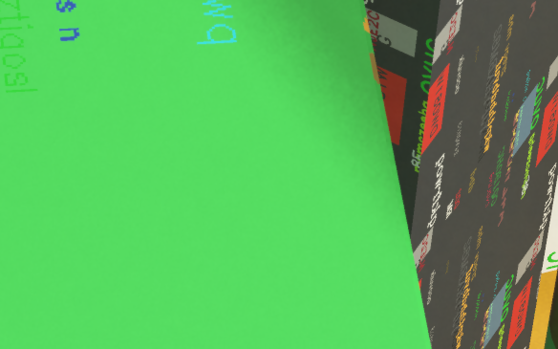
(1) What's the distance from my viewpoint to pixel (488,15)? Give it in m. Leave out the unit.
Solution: 0.577
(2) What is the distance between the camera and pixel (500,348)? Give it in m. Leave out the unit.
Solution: 0.676
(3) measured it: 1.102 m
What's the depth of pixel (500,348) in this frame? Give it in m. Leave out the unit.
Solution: 1.102
